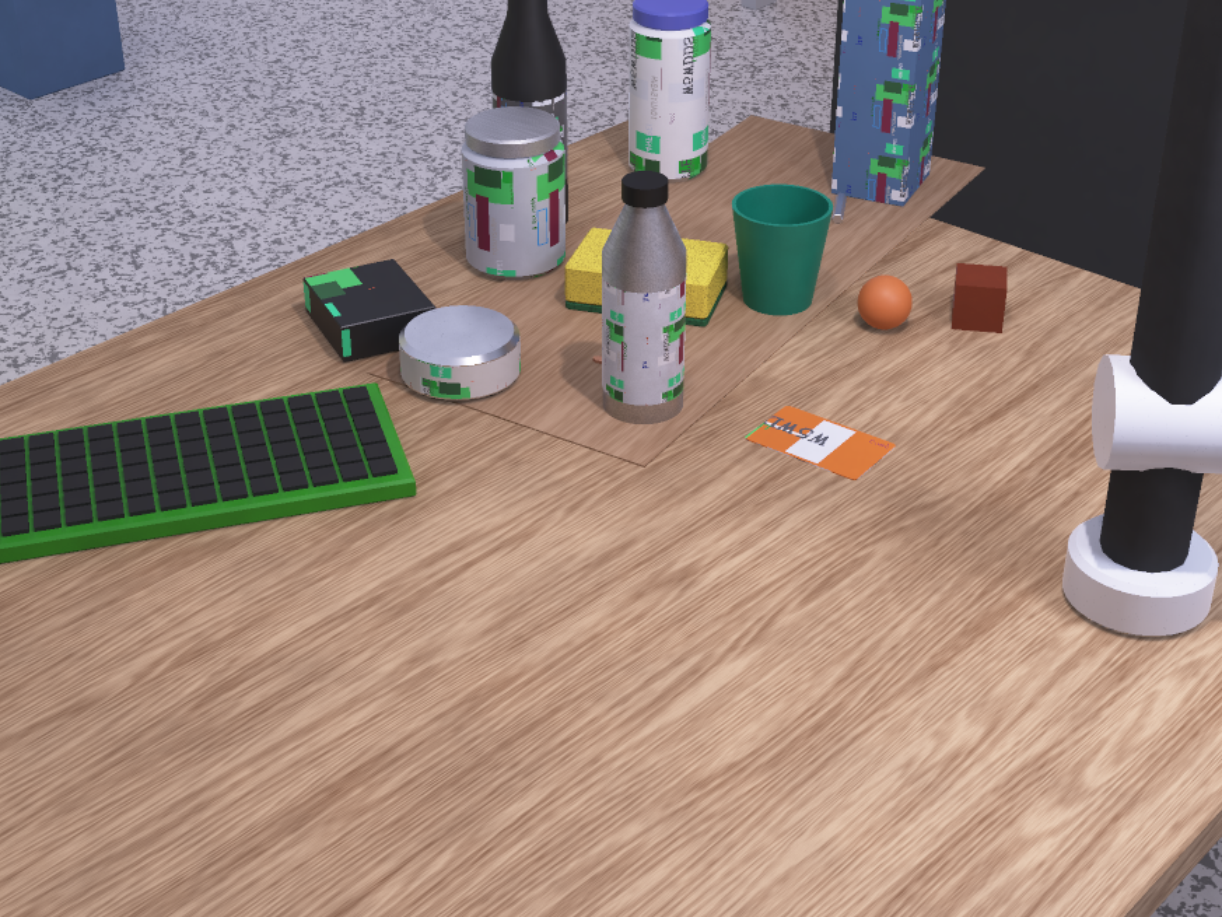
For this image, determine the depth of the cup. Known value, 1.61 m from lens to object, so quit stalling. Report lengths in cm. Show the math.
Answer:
Distance = 161.0 cm (as stated)
There's nothing to calculate: the depth is 161.0 cm.
